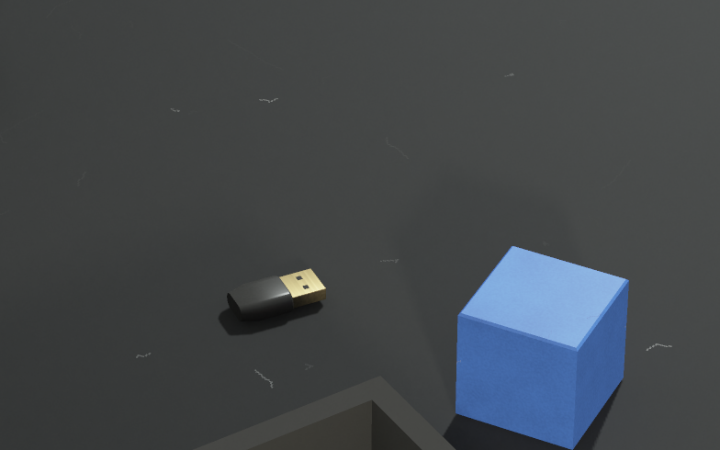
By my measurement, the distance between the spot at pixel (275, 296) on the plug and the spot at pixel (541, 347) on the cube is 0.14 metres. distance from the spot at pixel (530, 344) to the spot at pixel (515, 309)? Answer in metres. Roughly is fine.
0.02

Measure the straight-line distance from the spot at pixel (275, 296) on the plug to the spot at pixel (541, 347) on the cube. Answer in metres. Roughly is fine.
0.14

